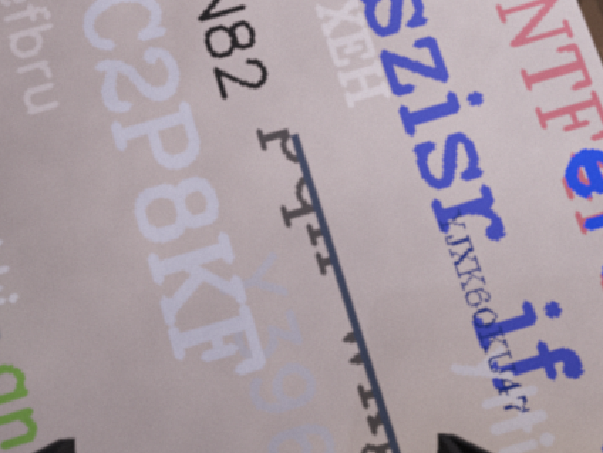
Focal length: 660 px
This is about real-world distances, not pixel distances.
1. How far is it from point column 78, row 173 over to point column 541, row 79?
7 inches.
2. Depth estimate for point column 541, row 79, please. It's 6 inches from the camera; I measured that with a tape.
6 inches.
